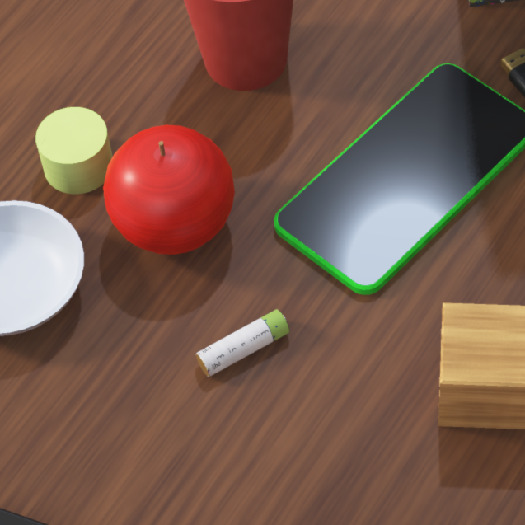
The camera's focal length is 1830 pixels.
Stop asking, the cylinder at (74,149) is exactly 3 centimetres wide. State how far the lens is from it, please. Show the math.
Real size ~ 3.0 cm (as stated)
Edge pixels: (40, 159), (109, 142)
Apparent size = sqrt((109 - 40)**2 + (159 - 142)**2) = 71 px
Distance from the camera = focal length * real size / apparent size = 1830 * 3.0 / 71 = 77.3 cm
